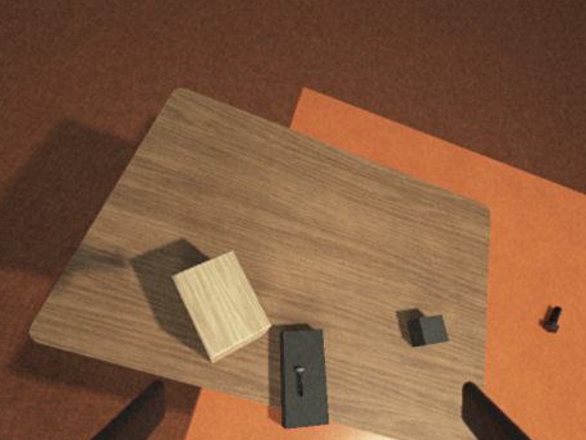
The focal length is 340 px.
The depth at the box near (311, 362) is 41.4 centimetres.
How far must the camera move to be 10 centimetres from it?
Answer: 31.4 centimetres
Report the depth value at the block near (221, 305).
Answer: 35.2 centimetres
